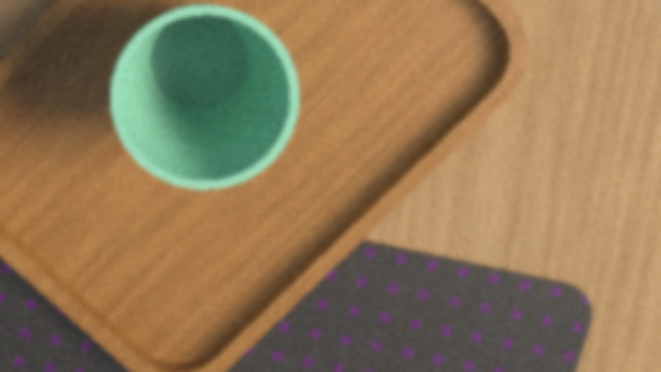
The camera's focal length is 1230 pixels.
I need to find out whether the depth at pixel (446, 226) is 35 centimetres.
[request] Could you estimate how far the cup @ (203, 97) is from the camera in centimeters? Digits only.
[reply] 50.8
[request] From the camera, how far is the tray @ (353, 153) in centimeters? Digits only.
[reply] 52.7
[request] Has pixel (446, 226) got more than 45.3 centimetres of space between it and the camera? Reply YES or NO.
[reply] YES.
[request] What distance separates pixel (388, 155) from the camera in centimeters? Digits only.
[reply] 52.9
